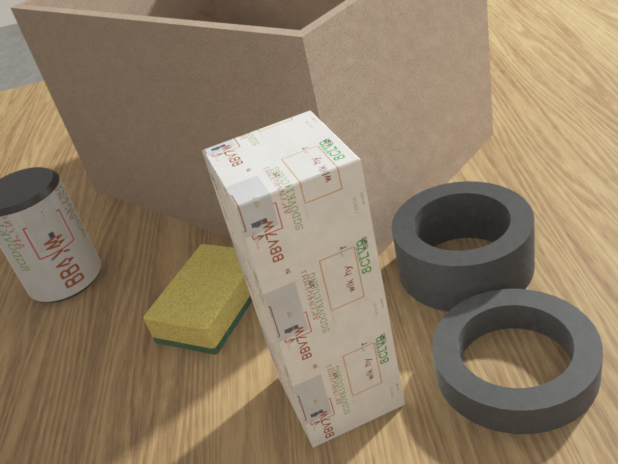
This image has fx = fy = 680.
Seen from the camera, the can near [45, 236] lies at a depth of 0.605 m.
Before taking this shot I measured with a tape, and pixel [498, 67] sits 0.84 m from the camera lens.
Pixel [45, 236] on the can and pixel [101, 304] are 0.079 m apart.
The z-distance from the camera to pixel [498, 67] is 0.84 m.
